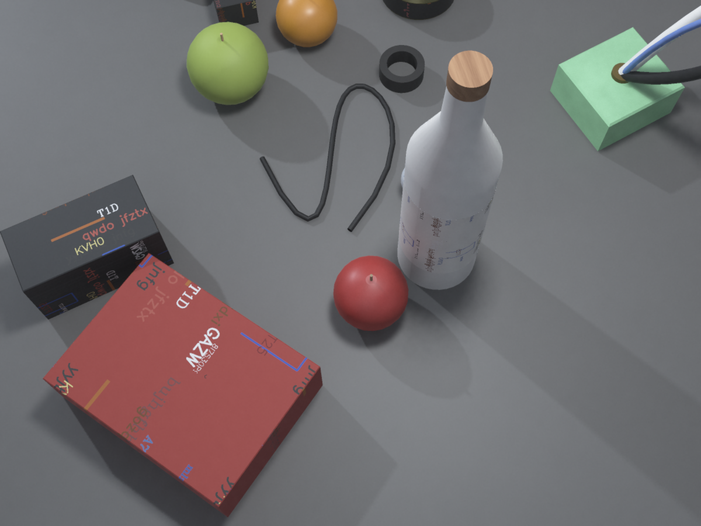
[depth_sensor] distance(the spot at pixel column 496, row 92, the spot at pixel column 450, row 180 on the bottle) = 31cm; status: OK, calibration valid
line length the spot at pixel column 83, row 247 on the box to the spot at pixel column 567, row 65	50.8cm
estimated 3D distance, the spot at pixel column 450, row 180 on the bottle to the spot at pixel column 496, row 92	31cm
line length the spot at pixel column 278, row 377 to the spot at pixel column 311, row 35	38.1cm
